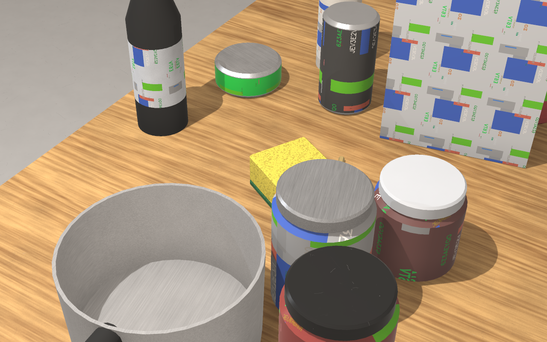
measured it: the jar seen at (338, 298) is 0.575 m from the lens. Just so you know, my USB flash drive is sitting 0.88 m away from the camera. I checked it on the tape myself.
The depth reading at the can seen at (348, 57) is 0.996 m.
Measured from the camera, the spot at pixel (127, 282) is 0.805 m away.
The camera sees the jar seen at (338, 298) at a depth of 0.575 m.
